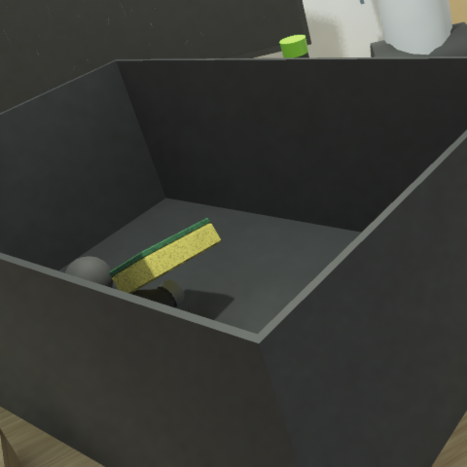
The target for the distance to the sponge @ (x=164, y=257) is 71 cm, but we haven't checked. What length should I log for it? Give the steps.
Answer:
Depth ≈ 70.1 cm
Endpoints: (116, 284), (213, 228)
Size in the image = sqrt((213 - 116)^2 + (284 - 228)^2) = 112 px
Focal length ≈ 680 px
Real size = depth * size in the image / focal length = 70.1 * 112 / 680 = 11.5 cm
